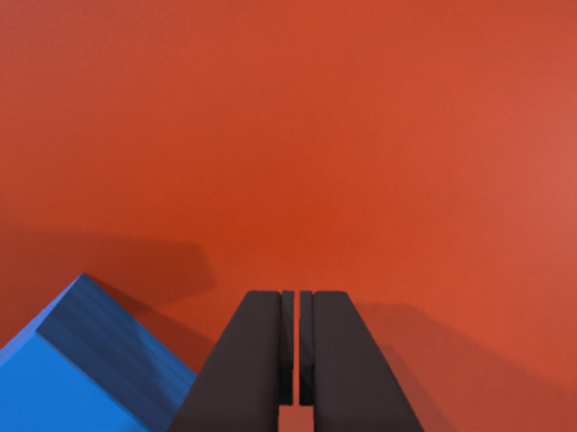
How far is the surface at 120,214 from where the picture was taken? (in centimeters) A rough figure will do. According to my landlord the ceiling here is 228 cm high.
Depth: 11 cm.

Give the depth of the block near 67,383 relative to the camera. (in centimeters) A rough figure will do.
Close to 9 cm.

